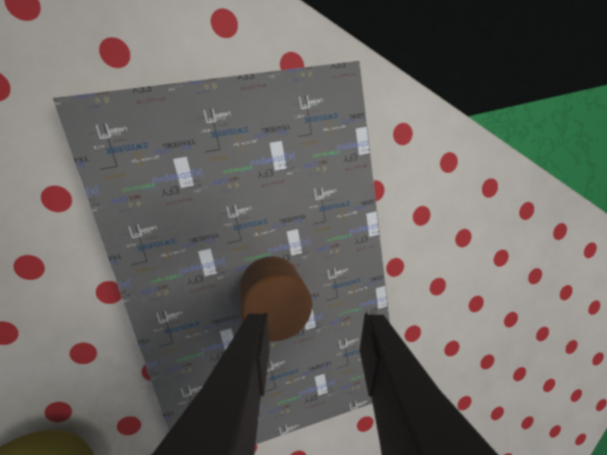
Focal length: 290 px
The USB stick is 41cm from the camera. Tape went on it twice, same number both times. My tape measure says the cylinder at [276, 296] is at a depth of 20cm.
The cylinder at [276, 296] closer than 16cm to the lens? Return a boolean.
false
